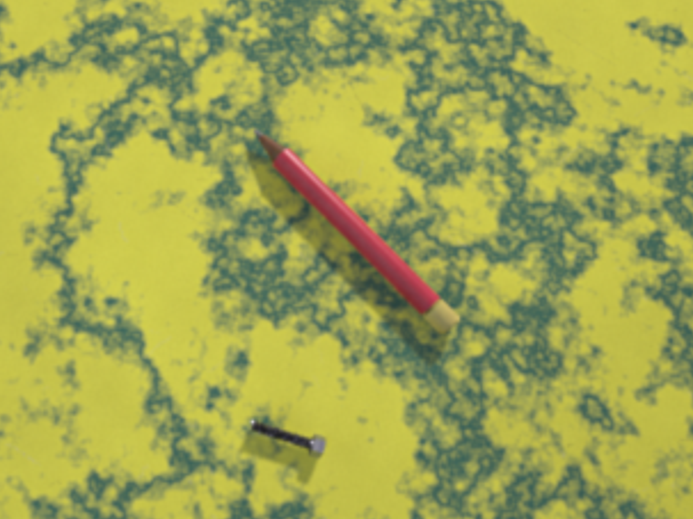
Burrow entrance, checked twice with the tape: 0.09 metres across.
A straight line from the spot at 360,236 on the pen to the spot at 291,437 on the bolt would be 0.07 metres long.
